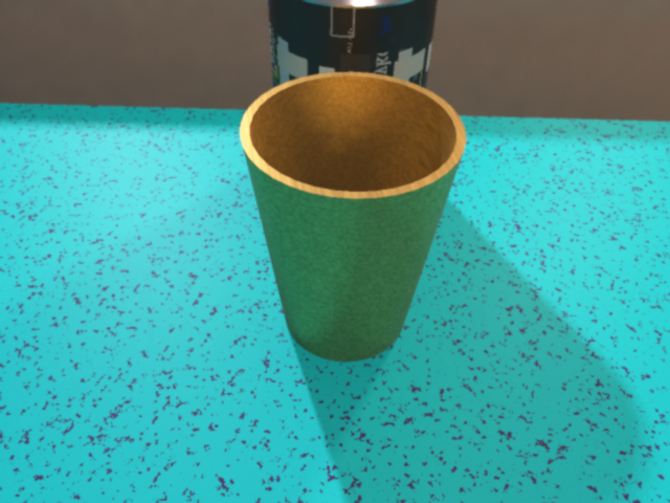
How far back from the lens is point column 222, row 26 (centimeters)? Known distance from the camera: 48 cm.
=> 48 cm.
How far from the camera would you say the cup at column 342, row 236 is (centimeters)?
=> 18.7 cm.
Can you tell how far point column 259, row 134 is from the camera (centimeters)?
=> 21 cm.
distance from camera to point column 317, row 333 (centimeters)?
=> 23.4 cm.
